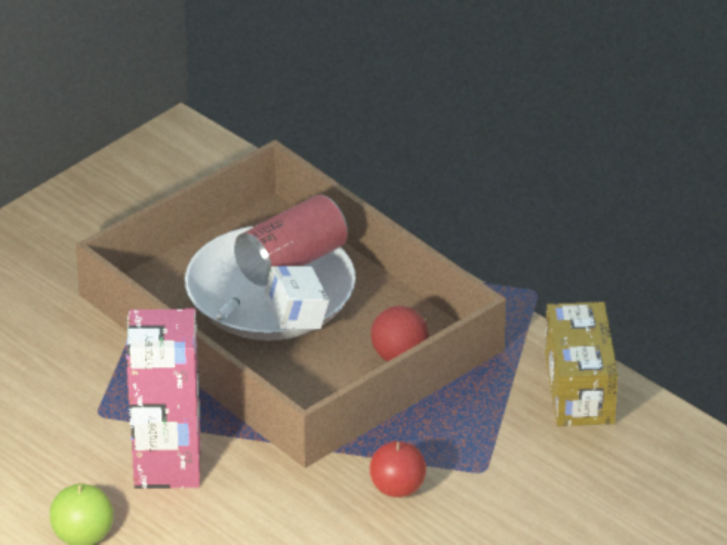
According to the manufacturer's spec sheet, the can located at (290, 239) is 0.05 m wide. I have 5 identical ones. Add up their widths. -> 0.25 m
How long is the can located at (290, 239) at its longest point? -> Approximately 0.1 m
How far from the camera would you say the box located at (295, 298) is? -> Approximately 2.99 m
